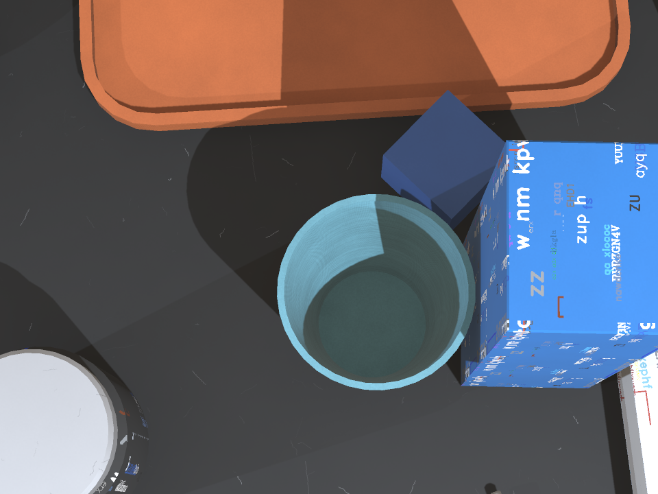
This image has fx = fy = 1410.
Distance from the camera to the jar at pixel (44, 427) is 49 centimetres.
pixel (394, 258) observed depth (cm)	55
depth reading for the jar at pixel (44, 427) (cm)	49
